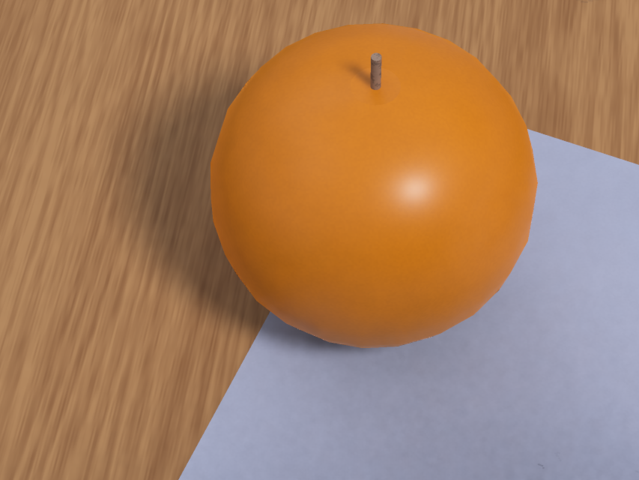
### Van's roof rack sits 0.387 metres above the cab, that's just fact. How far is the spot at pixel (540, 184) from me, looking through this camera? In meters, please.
0.481 metres.

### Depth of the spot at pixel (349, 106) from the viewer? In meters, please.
0.399 metres.

